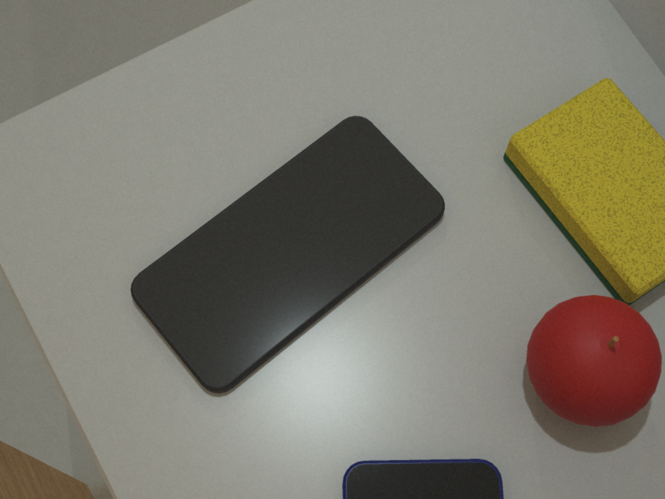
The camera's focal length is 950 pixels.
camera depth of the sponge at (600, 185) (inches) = 19.1
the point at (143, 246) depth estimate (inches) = 19.6
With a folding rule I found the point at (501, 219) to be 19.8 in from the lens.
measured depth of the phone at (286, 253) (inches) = 19.2
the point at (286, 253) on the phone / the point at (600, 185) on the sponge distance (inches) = 6.5
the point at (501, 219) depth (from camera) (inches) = 19.8
